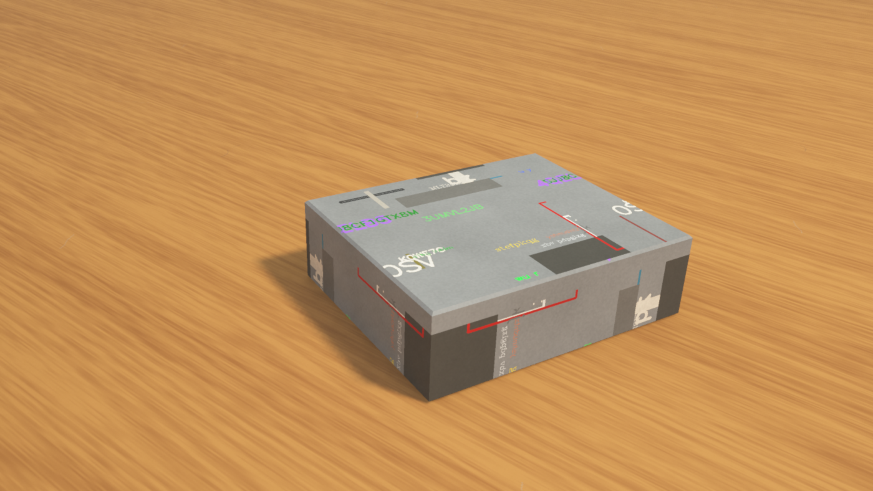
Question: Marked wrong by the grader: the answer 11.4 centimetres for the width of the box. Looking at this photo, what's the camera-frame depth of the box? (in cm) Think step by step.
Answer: Real size ~ 10.4 cm
Opposite edges: (338, 307), (687, 234)
Apparent size = sqrt((687 - 338)**2 + (307 - 234)**2) = 357 px
Focal length ~ 850 px
Distance = focal length * real size / apparent size = 850 * 10.4 / 357 = 24.8 cm
